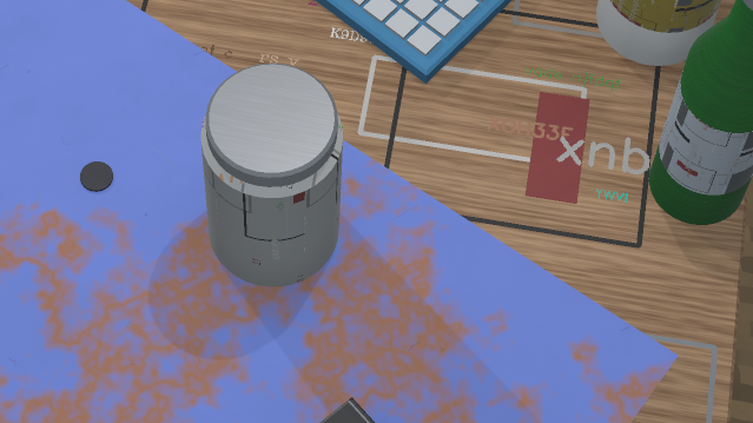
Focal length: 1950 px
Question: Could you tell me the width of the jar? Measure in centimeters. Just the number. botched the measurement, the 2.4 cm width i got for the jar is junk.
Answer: 7.8

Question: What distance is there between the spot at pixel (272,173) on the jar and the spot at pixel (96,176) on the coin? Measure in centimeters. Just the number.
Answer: 19.5

